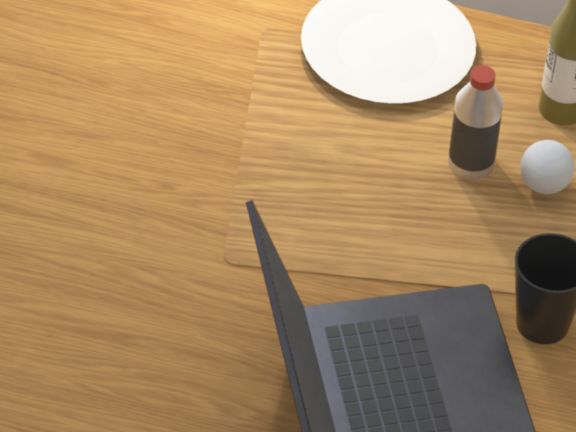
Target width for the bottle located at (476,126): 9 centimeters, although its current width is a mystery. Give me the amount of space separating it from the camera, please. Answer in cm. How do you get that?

True size: about 5.6 cm
Edges: (453, 119), (499, 125)
Size in the image = sqrt((499 - 453)^2 + (125 - 119)^2) = 46 px
Focal length: about 2380 px
Distance = focal length * true size / size in the image = 2380 * 5.6 / 46 = 289.7 cm
